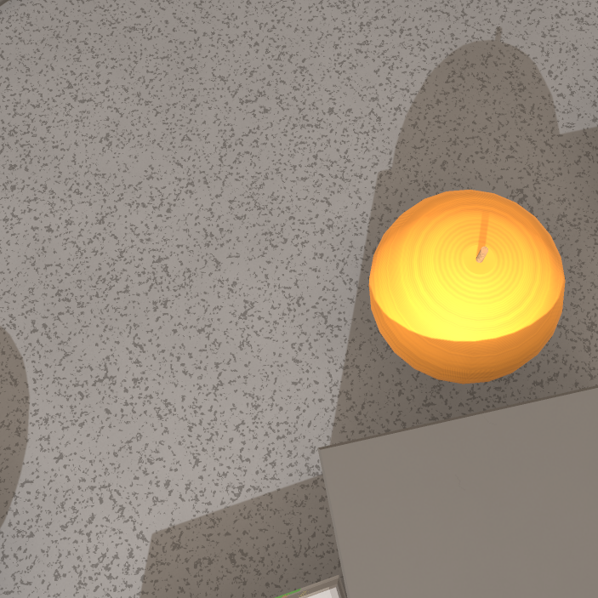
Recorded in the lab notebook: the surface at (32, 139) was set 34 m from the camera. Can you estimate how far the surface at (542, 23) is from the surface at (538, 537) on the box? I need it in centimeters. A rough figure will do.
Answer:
25 cm
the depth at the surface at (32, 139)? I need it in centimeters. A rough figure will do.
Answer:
34 m can't be right. It looks like about 34 cm.
